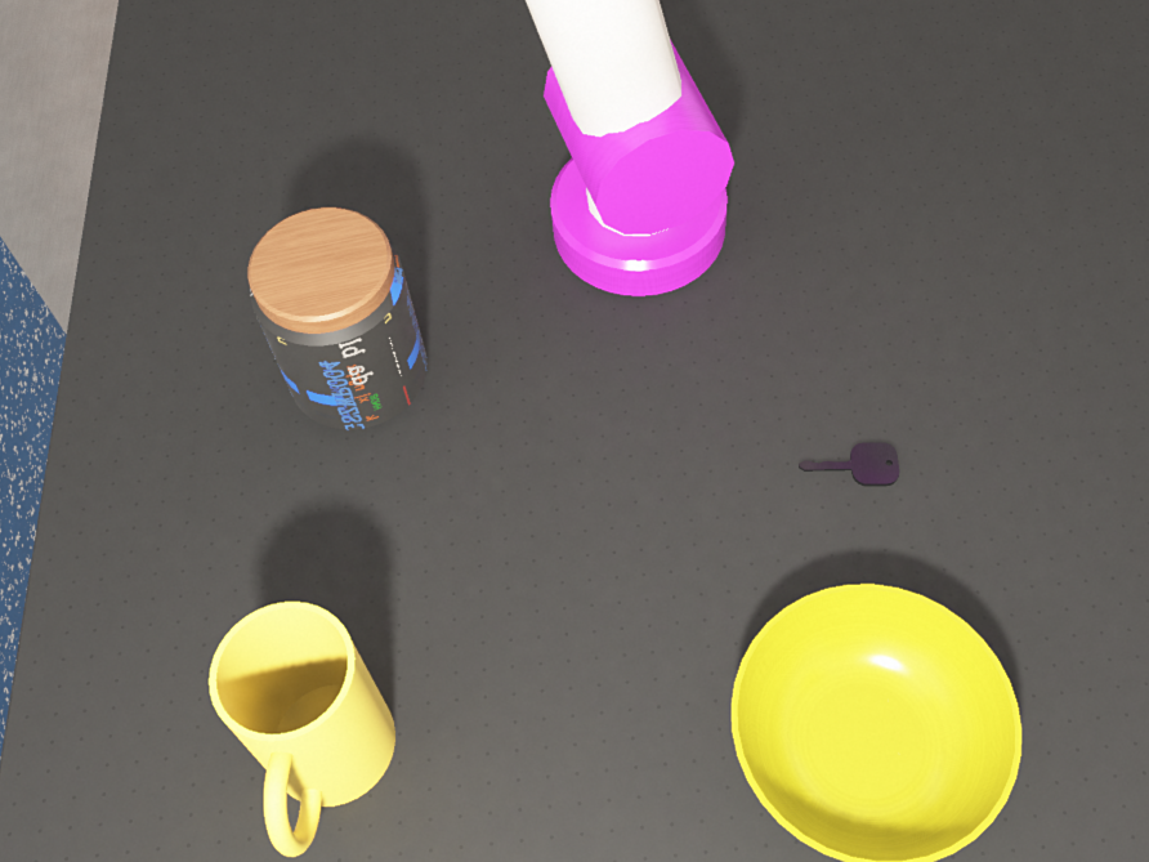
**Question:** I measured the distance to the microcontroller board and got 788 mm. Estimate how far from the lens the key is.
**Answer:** 787 mm

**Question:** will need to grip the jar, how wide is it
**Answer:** 82 mm

